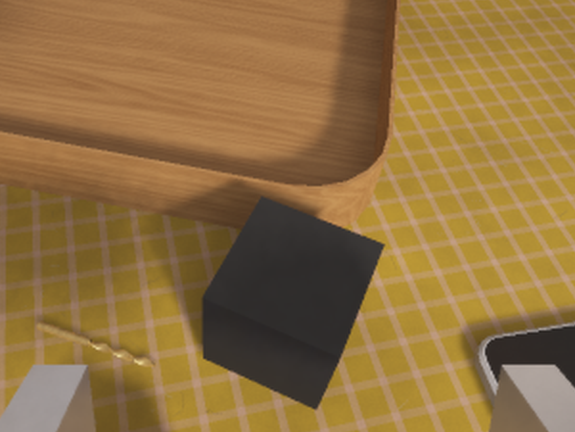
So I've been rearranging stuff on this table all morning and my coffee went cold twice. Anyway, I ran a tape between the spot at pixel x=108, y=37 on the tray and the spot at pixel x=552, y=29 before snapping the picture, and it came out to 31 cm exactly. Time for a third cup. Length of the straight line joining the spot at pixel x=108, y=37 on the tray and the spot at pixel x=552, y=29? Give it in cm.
31 cm

